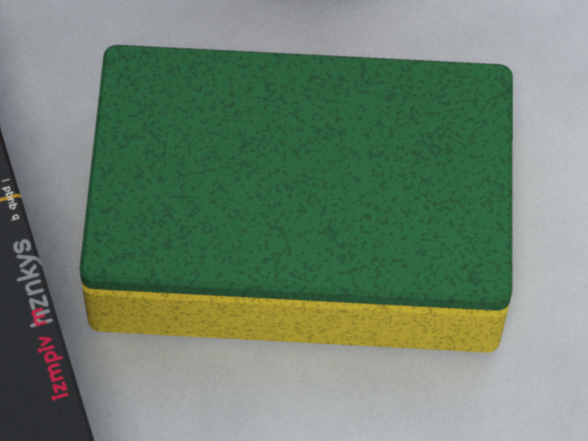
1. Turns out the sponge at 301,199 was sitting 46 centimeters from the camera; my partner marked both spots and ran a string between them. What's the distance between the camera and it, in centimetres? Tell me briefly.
46cm, as you mentioned.
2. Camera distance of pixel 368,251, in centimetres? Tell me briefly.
Depth: 45.4cm.
